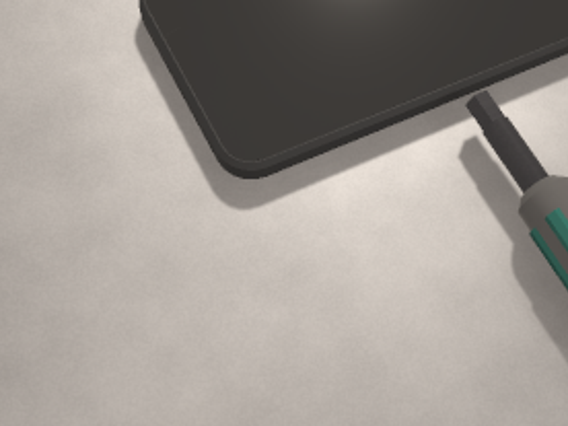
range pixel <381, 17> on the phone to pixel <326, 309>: 9.1 cm.
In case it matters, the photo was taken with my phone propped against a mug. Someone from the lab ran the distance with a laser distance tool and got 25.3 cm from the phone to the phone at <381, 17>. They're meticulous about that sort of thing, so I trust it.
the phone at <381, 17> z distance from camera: 25.3 cm.
